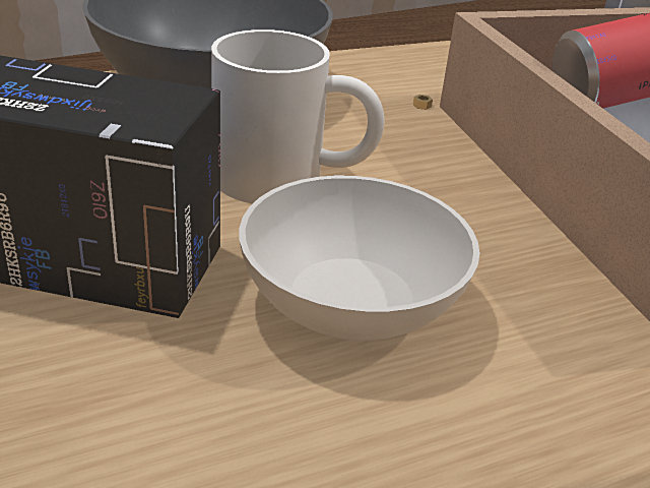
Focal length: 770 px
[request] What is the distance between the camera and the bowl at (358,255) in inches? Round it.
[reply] 17 inches
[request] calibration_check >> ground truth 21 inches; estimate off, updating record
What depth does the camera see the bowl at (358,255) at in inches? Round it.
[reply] 21 inches
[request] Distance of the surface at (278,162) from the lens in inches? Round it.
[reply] 23 inches
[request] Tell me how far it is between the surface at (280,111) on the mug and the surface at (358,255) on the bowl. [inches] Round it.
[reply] 5 inches
